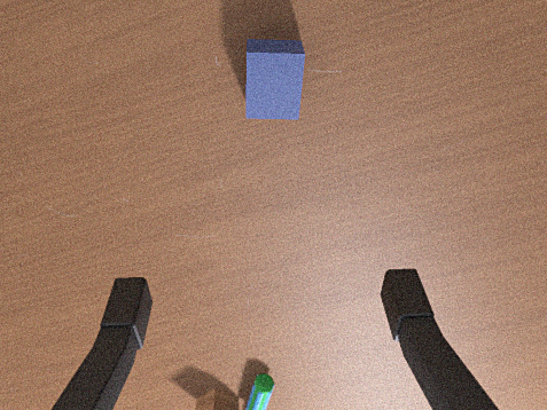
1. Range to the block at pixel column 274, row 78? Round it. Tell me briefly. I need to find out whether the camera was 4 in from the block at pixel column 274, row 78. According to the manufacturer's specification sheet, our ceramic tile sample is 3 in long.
About 8 in from the camera.
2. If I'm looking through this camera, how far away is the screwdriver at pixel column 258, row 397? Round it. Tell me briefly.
Estimated at 17 in.
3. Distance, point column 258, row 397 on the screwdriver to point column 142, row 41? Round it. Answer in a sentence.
I'd say 14 in.
